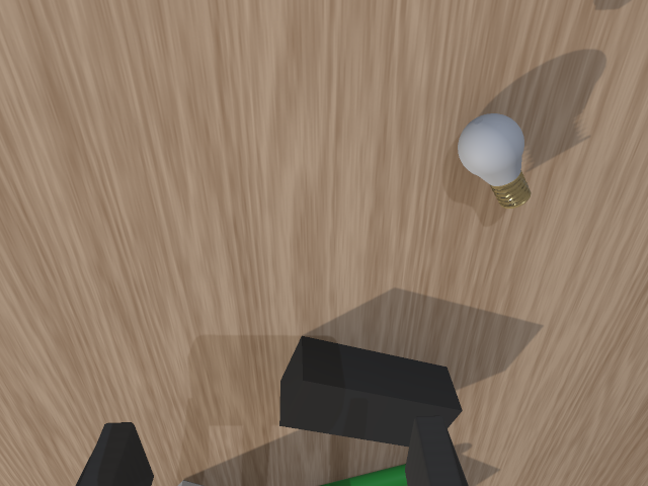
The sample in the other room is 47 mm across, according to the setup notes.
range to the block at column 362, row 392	208 mm
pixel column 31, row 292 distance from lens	198 mm
